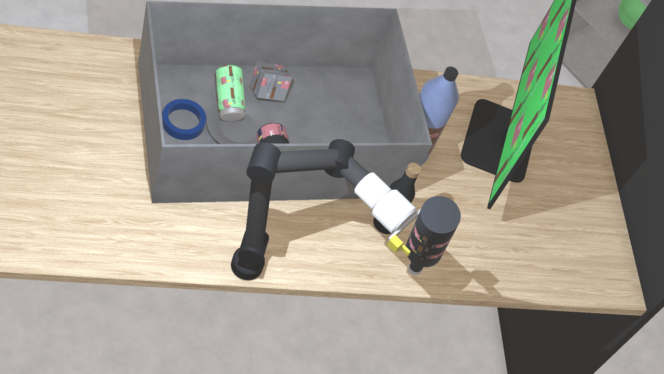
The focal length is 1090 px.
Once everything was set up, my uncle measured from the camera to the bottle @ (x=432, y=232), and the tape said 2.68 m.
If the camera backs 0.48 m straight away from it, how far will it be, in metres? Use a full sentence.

It works out to 3.16 m.

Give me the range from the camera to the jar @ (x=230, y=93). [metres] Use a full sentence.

In camera coordinates, the jar @ (x=230, y=93) has a depth of 3.38 m.

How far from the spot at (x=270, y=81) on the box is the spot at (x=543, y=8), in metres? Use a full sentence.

Going straight from the spot at (x=270, y=81) on the box to the spot at (x=543, y=8) covers 2.69 m.

